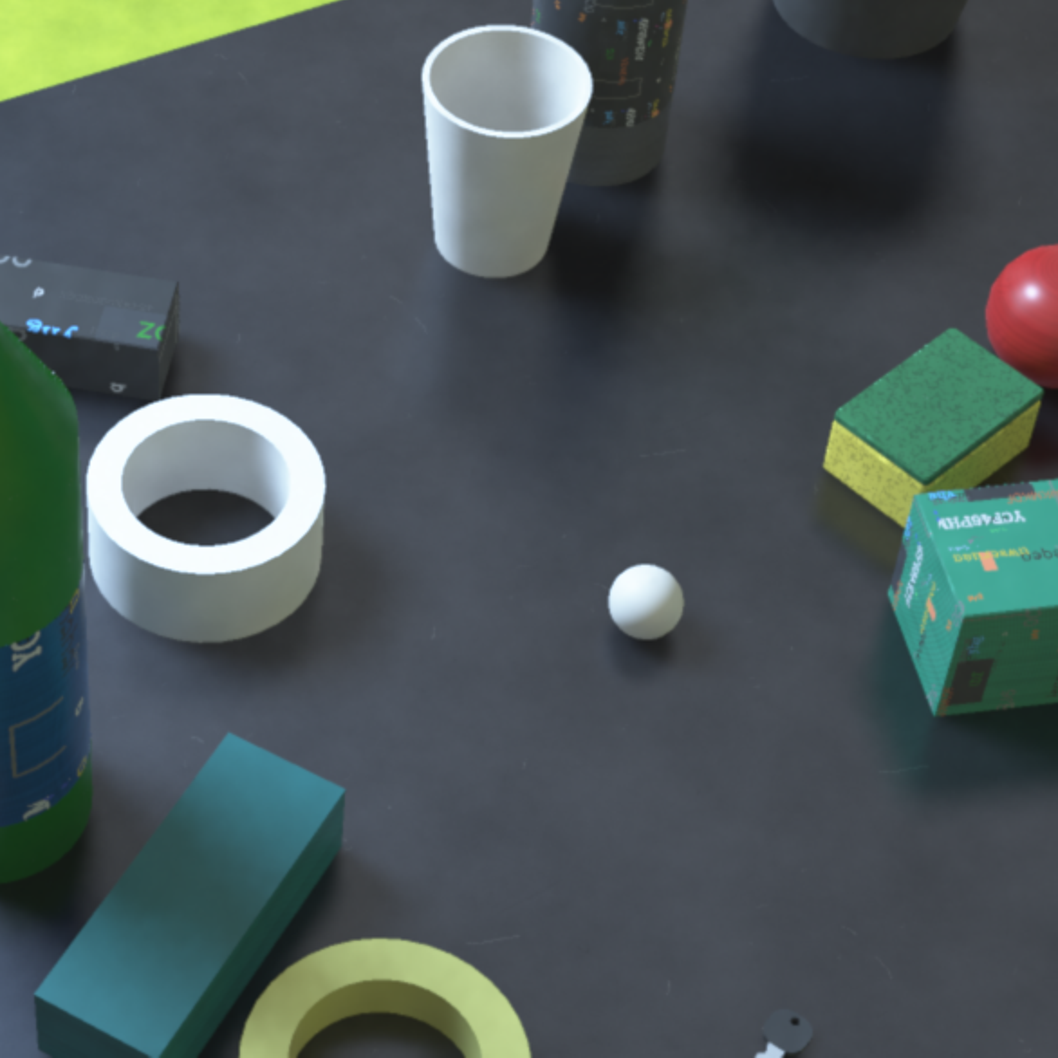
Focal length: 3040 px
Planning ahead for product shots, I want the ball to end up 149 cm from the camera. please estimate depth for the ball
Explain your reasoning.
Actual size ≈ 3.1 cm
Opposite edges: (620, 576), (671, 627)
Size in pixels = √((671 − 620)² + (627 − 576)²) = 72 px
Distance from the camera = focal length × actual size / size in pixels = 3040 × 3.1 / 72 = 130.9 cm
